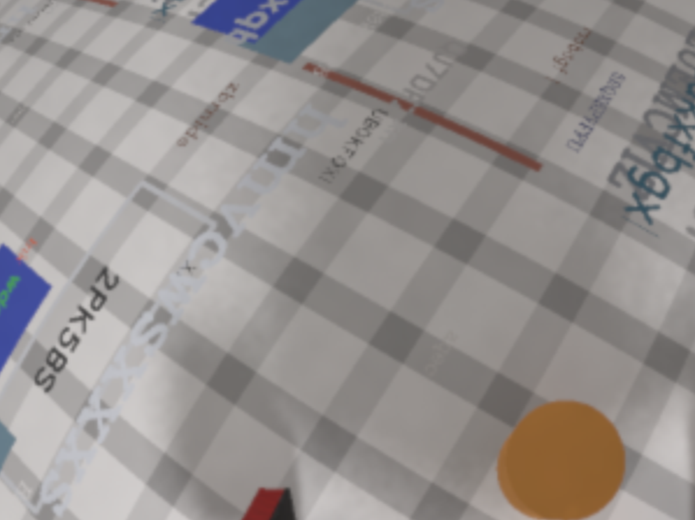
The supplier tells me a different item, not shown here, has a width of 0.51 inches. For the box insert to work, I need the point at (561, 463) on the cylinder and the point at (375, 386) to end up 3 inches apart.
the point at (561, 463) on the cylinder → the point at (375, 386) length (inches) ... 2
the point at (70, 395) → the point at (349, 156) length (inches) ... 5
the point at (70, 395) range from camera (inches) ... 7
